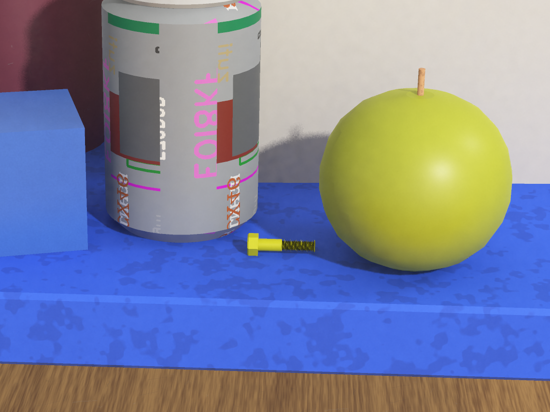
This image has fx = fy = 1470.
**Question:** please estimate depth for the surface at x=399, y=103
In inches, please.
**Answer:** 22

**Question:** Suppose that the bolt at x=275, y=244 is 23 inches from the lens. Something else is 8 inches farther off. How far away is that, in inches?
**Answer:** 31

